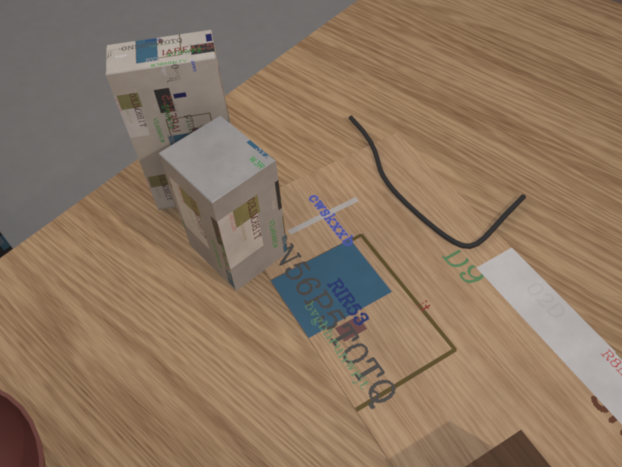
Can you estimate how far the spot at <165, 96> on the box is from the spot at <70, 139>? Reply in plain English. Close to 1701mm.
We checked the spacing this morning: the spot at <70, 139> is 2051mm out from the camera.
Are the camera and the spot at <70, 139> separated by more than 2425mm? Nope
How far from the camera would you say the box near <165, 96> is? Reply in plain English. 510mm.
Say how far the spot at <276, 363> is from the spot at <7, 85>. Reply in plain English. I get 2144mm.
